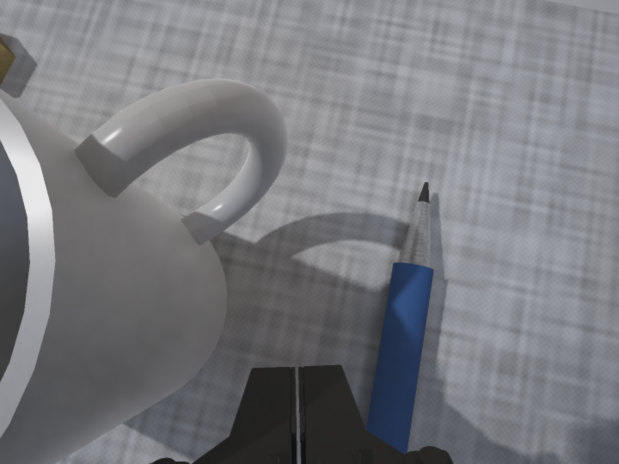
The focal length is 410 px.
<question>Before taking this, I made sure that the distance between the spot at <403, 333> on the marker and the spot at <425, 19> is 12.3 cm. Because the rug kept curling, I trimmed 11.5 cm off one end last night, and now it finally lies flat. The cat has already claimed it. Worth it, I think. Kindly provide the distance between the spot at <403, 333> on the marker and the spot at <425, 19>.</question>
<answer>12.3 cm</answer>
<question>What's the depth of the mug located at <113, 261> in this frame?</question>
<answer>6.4 cm</answer>
